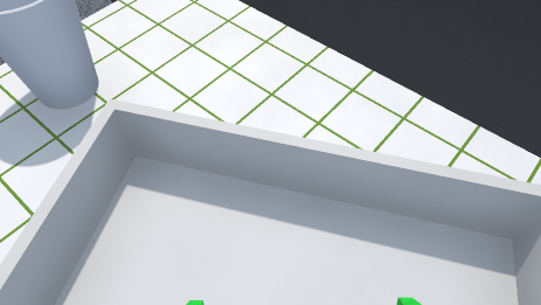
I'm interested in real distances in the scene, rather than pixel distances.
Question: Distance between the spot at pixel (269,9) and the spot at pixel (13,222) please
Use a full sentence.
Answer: The Euclidean distance from the spot at pixel (269,9) to the spot at pixel (13,222) measures 1736 millimetres.

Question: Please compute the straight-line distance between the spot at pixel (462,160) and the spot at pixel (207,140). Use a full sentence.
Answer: As the crow flies, the spot at pixel (462,160) to the spot at pixel (207,140) is 179 millimetres.

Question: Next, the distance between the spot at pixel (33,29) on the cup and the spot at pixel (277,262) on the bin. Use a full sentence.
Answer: A string stretched from the spot at pixel (33,29) on the cup to the spot at pixel (277,262) on the bin would measure 207 millimetres.

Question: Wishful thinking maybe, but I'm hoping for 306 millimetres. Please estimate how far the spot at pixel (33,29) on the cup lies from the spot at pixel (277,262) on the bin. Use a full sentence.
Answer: The Euclidean distance from the spot at pixel (33,29) on the cup to the spot at pixel (277,262) on the bin measures 207 millimetres.

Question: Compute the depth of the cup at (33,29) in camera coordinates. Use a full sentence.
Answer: The distance between the lens and the cup at (33,29) is 244 millimetres.

